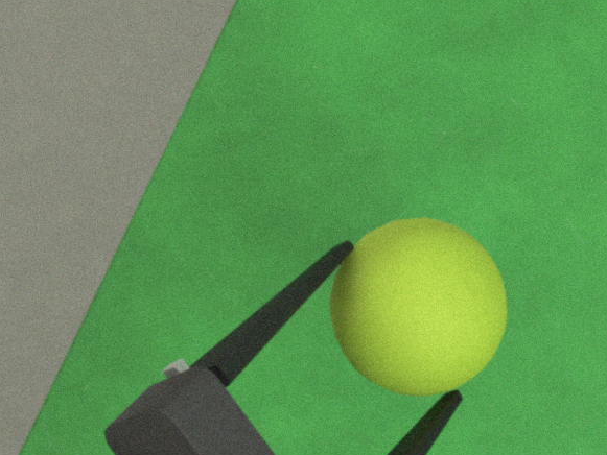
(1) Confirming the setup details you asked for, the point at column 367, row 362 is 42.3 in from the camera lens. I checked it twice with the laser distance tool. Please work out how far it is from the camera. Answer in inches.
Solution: 42.3 in
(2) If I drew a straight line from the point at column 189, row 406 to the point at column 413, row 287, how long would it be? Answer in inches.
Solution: 6.5 in
